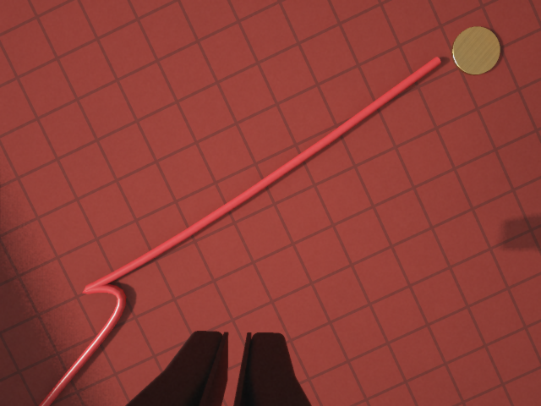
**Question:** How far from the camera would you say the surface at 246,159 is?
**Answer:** 188 millimetres

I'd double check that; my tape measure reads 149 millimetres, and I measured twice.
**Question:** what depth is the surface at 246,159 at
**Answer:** 149 millimetres

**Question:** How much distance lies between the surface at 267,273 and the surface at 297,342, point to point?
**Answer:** 32 millimetres

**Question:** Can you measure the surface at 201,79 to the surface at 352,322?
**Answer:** 120 millimetres

